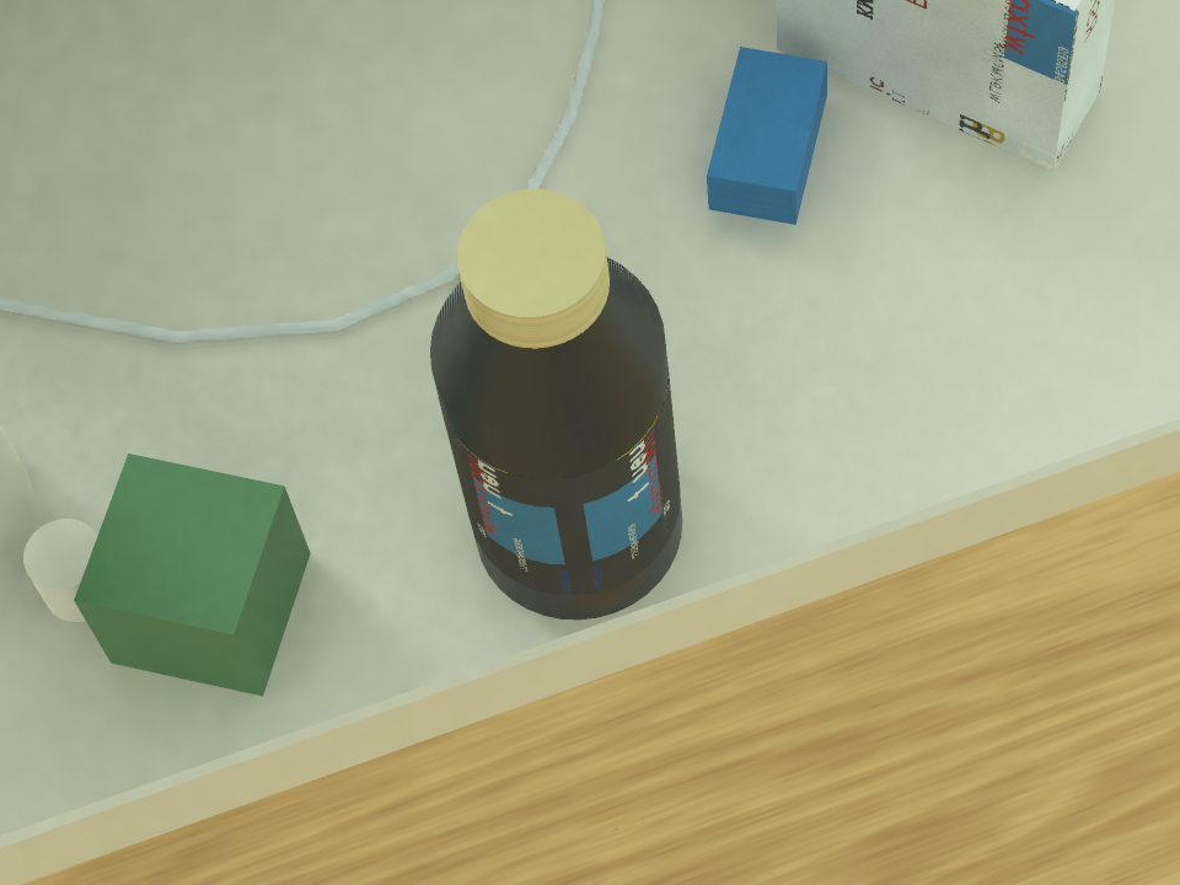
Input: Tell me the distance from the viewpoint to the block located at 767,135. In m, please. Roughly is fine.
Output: It's roughly 0.72 metres from the lens.
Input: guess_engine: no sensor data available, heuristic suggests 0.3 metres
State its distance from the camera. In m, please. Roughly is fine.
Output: Roughly 0.72 metres from the viewpoint.
